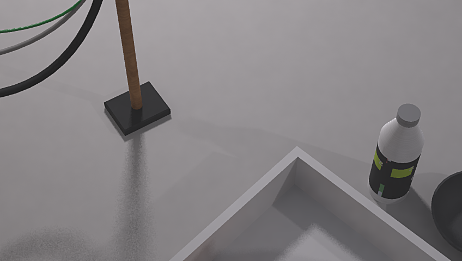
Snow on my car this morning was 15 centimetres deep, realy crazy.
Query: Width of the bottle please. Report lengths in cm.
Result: 5.8 centimetres.
